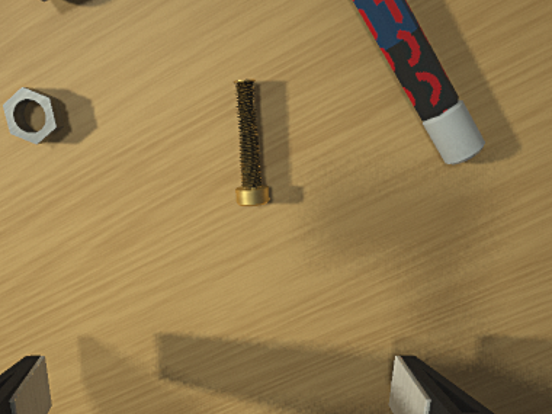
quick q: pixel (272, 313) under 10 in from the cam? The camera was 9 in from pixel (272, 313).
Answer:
Yep
